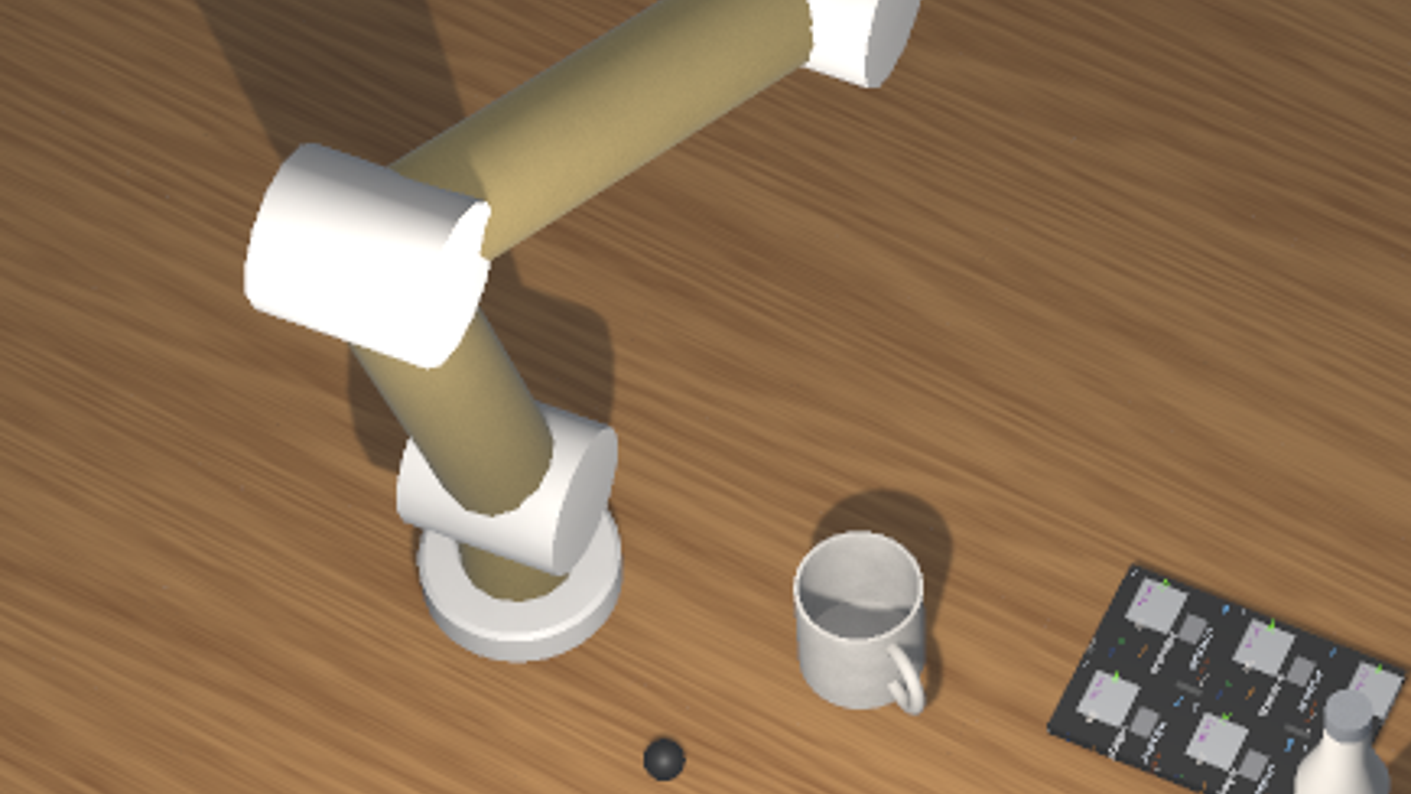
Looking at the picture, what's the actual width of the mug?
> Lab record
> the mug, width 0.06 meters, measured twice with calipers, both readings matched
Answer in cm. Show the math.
Physical span ~ 6.0 cm (given)
No estimate is needed, so the answer is 6.0 cm.
